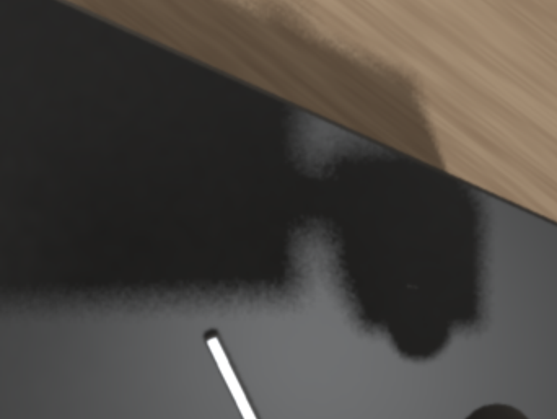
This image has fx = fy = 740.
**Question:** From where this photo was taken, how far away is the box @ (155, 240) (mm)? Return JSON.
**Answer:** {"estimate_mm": 131}

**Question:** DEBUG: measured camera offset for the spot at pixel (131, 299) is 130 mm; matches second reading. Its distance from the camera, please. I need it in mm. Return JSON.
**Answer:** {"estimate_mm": 130}

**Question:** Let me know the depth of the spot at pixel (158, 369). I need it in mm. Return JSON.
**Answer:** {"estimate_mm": 133}

